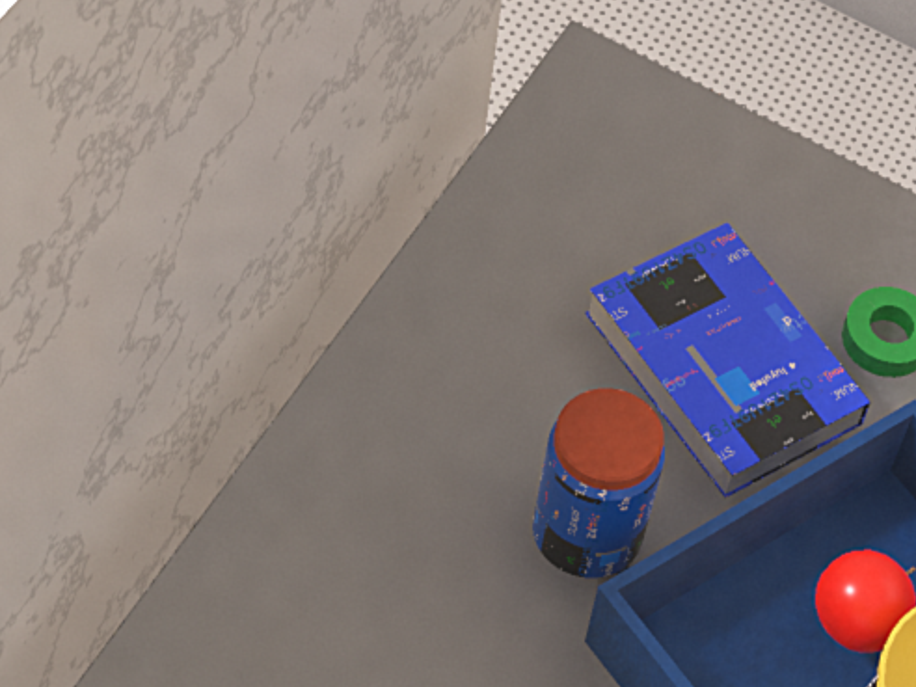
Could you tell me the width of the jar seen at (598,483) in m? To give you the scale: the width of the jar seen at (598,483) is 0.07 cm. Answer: 0.07 cm can't be right. It looks like about 0.07 metres.
